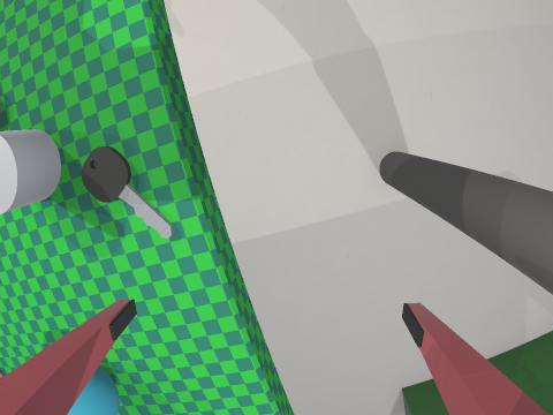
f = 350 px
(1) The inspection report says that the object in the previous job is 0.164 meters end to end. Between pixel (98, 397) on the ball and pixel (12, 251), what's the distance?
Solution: 0.094 meters.
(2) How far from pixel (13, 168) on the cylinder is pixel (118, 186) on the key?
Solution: 0.049 meters.
